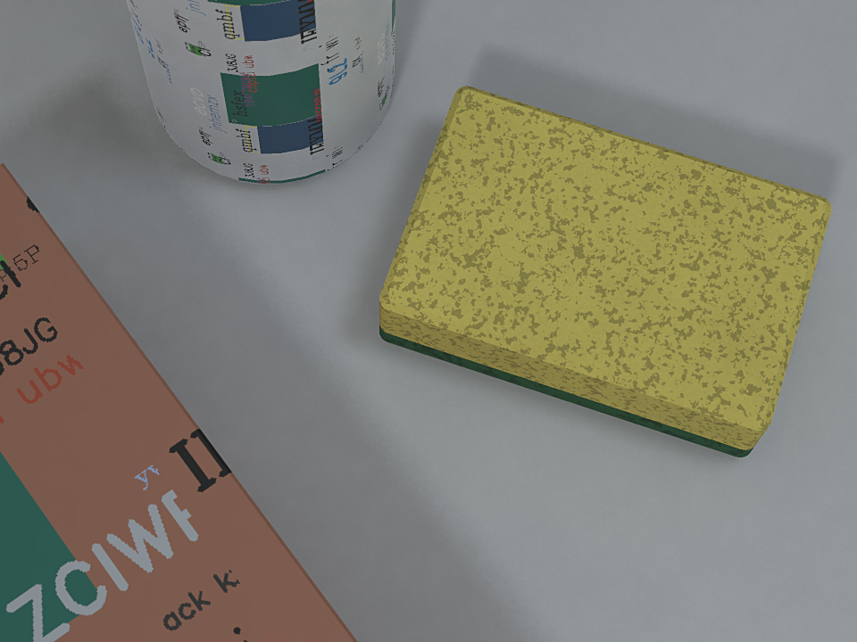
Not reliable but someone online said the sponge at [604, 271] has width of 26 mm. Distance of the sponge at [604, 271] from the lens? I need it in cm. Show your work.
Physical size ≈ 6.8 cm
Endpoints: (562, 398), (645, 142)
Size in pixels = √((645 − 562)² + (398 − 142)²) = 269 px
Focal length ≈ 1820 px
Distance = focal length × physical size / size in pixels = 1820 × 6.8 / 269 = 46.0 cm
